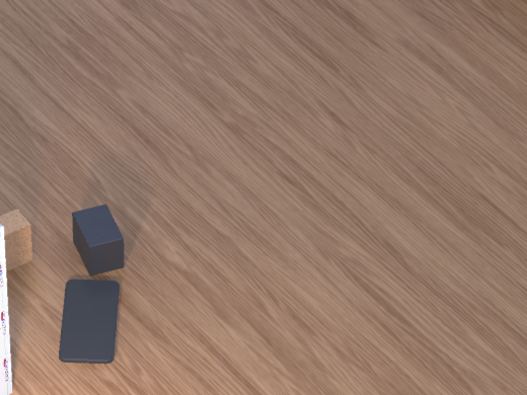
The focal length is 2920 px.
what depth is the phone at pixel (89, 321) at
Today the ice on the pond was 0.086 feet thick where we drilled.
around 13.4 feet
